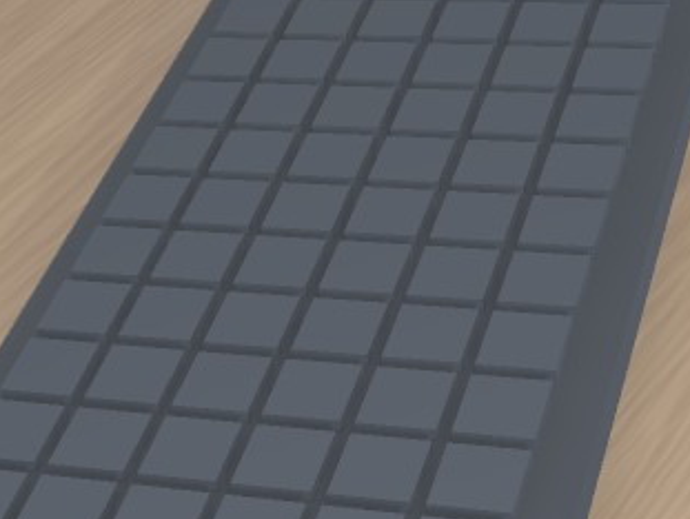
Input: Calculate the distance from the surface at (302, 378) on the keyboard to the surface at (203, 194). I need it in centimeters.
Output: Estimated: 7 centimetres.
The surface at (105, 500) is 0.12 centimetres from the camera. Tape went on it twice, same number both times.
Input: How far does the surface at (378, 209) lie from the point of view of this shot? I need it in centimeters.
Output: I'd say 43.6 centimetres.
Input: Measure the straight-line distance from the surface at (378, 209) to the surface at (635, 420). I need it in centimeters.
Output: Roughly 7.6 centimetres in a straight line.
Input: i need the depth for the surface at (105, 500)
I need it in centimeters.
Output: That 0.12 centimetres doesn't fit this picture. I'd estimate 37.8 centimetres.
